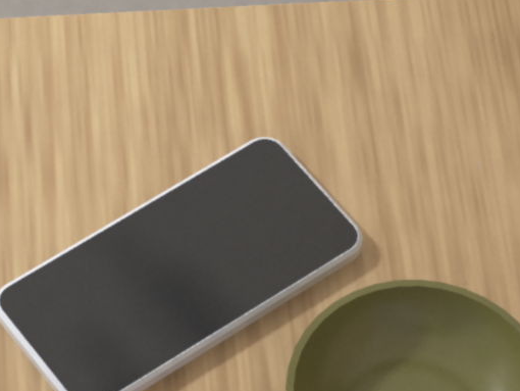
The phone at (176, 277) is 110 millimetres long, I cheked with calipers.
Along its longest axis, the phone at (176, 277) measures 110 millimetres.
